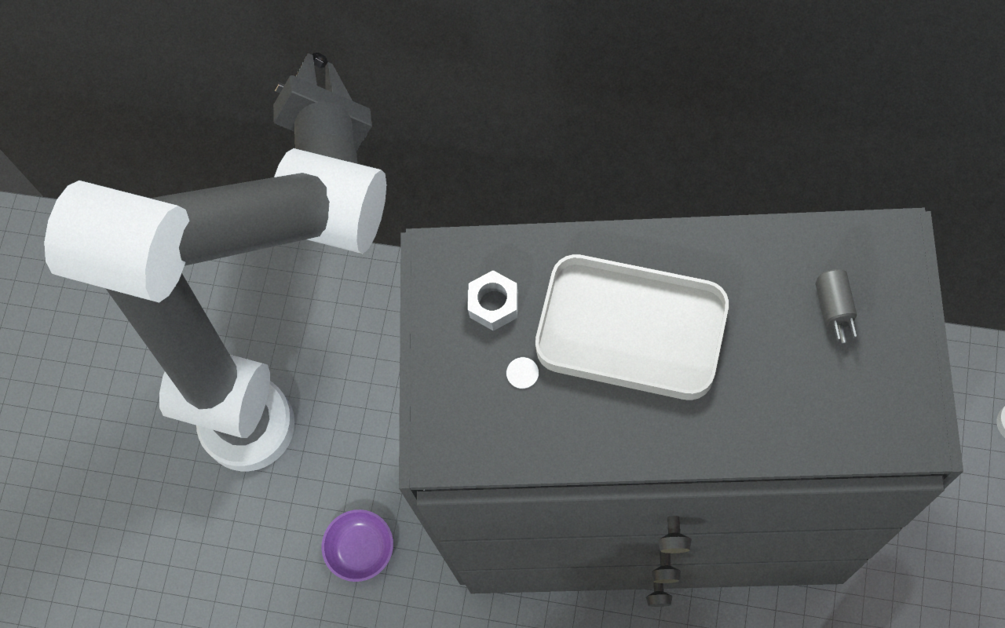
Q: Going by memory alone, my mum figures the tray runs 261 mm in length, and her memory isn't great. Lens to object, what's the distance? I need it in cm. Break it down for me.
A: Physical size ~ 14.4 cm
Edges: (543, 307), (720, 345)
Apparent size = sqrt((720 - 543)**2 + (345 - 307)**2) = 181 px
Focal length ~ 1420 px
Distance = focal length * physical size / apparent size = 1420 * 14.4 / 181 = 113.0 cm
